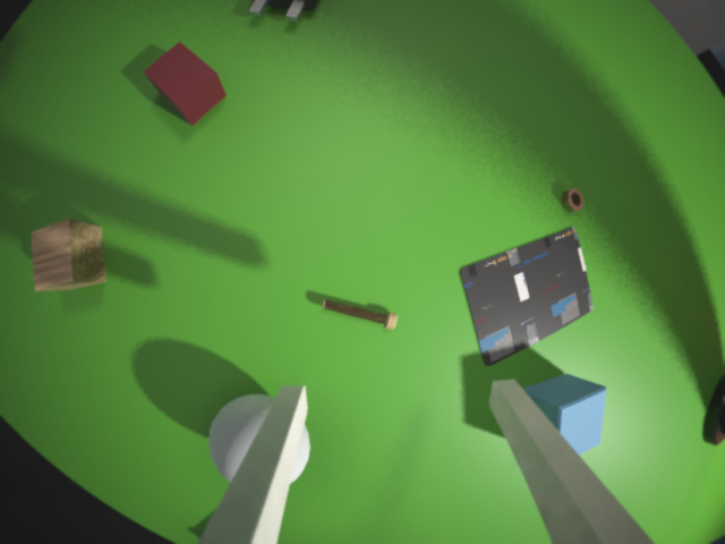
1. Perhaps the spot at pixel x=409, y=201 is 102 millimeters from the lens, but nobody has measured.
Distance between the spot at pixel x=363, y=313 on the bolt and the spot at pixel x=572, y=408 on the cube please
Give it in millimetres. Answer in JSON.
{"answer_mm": 114}
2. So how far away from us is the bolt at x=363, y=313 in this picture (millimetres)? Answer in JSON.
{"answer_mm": 146}
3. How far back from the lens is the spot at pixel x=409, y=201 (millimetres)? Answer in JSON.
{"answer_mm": 157}
